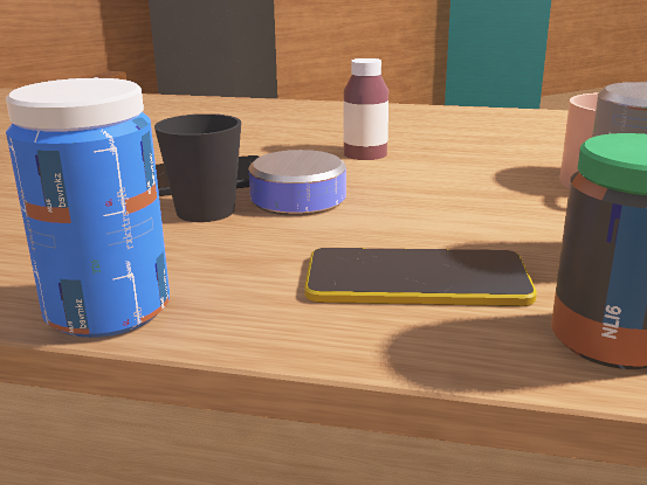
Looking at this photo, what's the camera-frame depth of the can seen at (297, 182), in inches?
22.8 in
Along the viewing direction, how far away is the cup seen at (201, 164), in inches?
22 in
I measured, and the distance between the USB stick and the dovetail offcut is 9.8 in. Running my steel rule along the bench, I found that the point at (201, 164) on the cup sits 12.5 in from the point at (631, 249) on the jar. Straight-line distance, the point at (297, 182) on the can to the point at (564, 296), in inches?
9.7 in
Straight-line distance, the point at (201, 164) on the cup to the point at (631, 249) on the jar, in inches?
12.5 in
